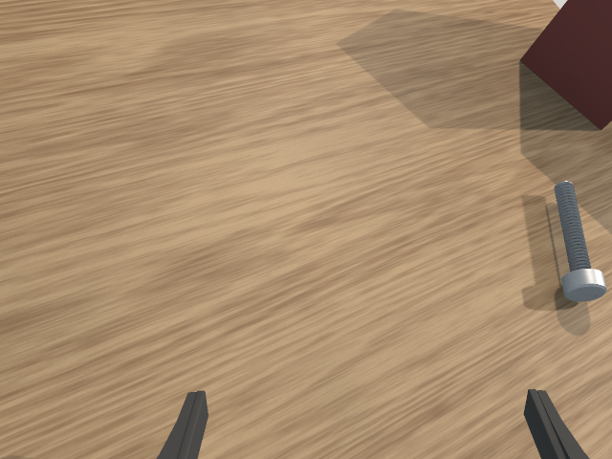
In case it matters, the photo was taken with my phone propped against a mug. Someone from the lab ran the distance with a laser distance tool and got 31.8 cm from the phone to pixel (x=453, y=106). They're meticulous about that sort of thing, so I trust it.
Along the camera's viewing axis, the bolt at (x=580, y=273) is 26.2 cm out.
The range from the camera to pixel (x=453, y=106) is 31.8 cm.
